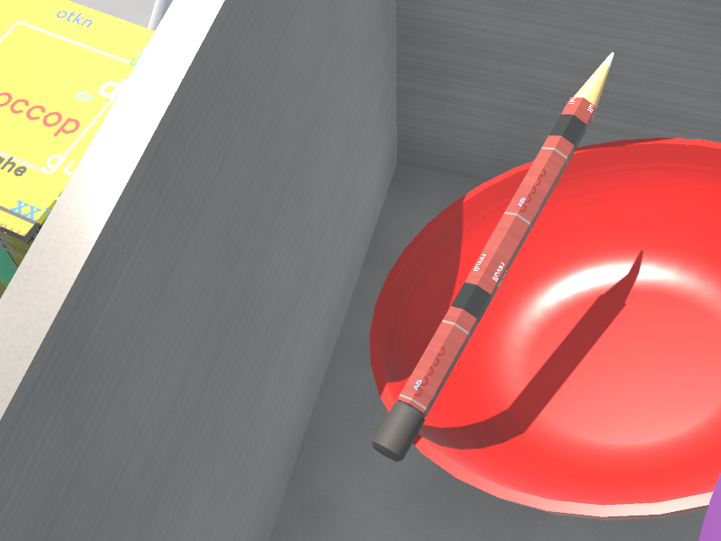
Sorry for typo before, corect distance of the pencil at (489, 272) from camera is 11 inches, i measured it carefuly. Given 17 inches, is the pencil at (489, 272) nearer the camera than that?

Yes

